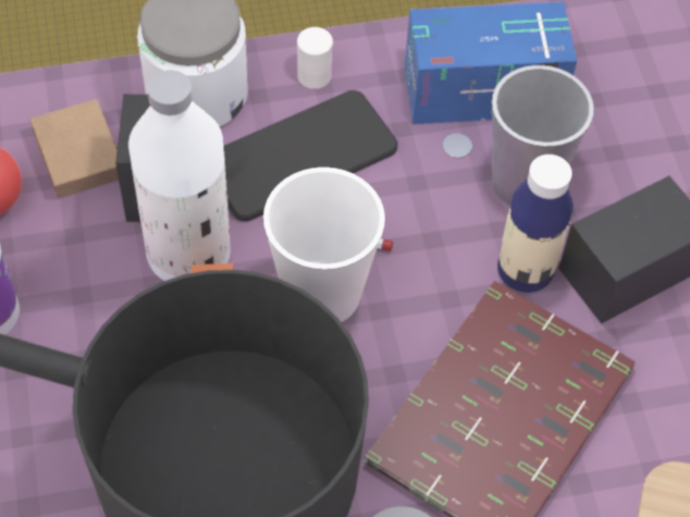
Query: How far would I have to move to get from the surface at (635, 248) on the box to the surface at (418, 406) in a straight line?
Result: About 8.1 inches.
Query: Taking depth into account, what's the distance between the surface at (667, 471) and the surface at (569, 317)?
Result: The distance is about 10 inches.
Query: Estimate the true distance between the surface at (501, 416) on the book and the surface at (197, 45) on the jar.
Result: My estimate is 14.9 inches.
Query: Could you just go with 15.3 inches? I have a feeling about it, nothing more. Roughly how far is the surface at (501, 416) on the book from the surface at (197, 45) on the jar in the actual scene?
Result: The distance is about 14.9 inches.
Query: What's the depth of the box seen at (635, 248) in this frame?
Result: Roughly 43.6 inches from the viewpoint.
